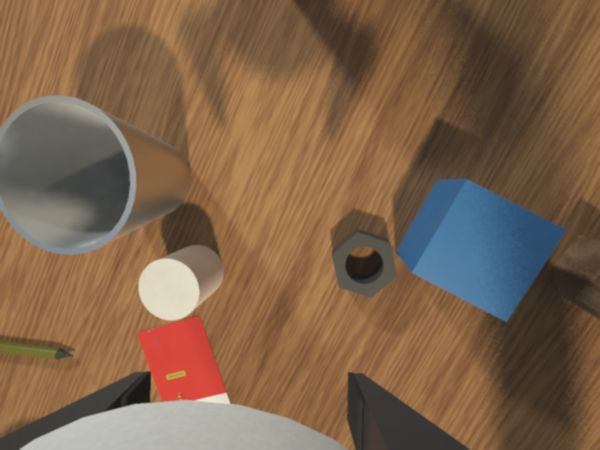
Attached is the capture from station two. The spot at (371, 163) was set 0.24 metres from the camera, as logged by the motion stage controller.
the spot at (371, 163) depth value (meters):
0.24
